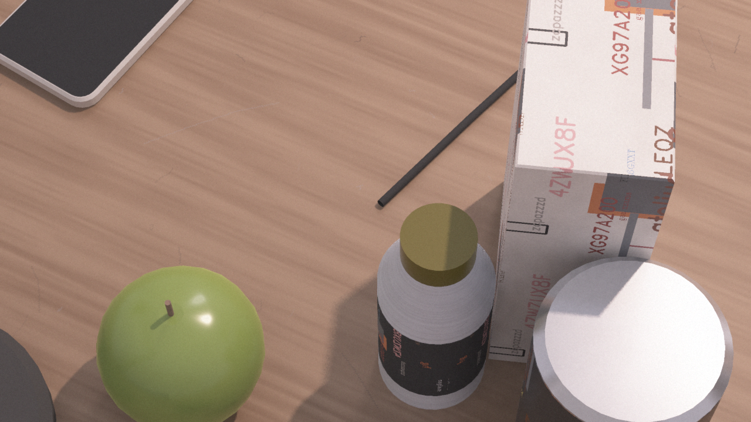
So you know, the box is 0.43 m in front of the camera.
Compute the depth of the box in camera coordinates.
0.43 m
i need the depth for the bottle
Approximately 0.47 m
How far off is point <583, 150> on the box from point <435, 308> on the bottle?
Approximately 0.08 m
